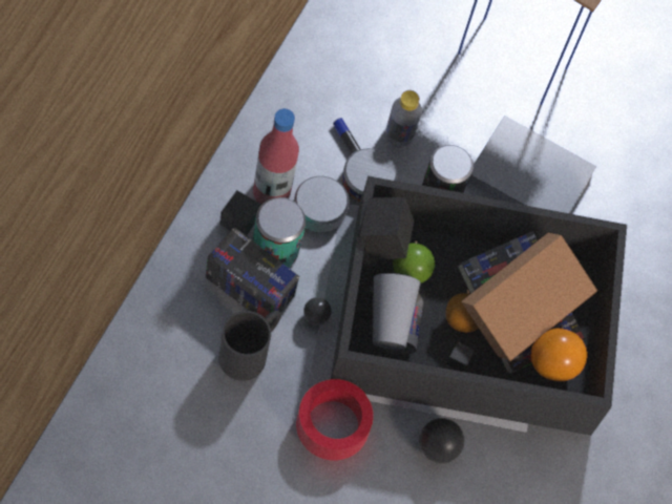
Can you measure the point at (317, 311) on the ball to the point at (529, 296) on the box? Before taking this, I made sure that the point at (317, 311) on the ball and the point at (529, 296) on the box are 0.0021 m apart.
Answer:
I think there's been a mix-up: it looks like 0.32 m, not 0.0021 m.
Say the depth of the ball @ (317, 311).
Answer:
2.65 m
